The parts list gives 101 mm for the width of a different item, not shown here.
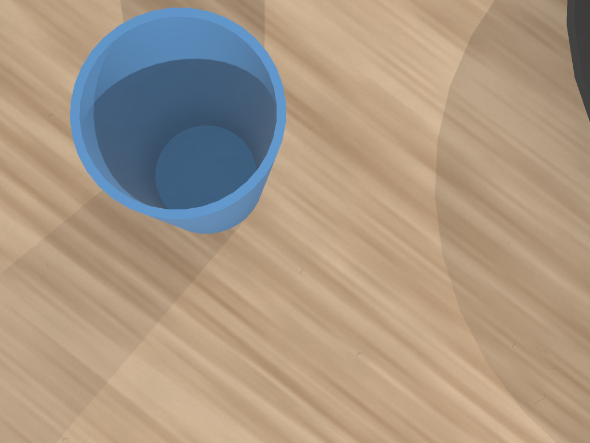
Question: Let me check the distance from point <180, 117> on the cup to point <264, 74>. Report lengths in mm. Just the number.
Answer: 96

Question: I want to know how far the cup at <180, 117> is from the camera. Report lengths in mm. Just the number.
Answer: 455

